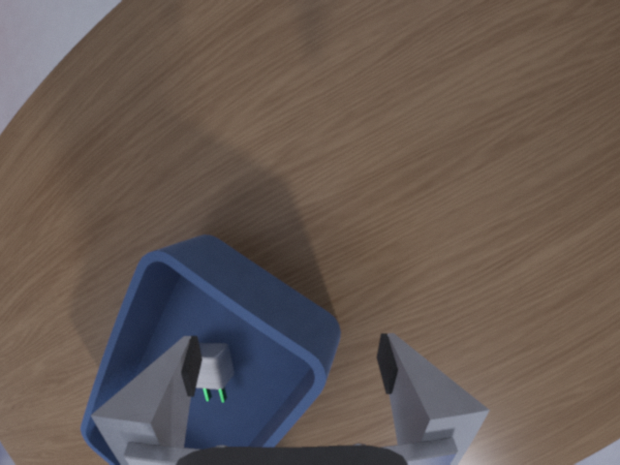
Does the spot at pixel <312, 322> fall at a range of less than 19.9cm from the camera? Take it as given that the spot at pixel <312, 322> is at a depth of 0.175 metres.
yes
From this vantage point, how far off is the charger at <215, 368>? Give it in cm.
19
